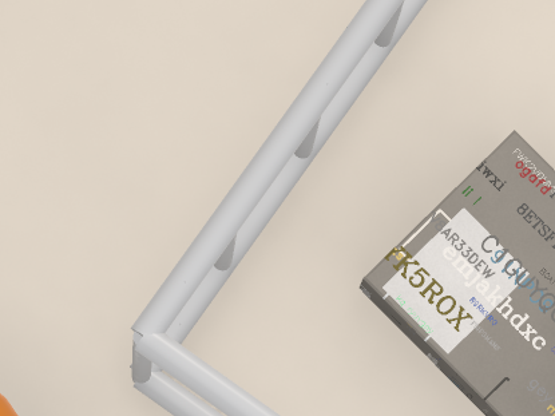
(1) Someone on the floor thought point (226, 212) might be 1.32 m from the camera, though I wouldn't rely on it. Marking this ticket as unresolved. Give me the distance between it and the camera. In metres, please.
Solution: Roughly 1.65 m
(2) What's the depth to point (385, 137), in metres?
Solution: Roughly 1.79 m
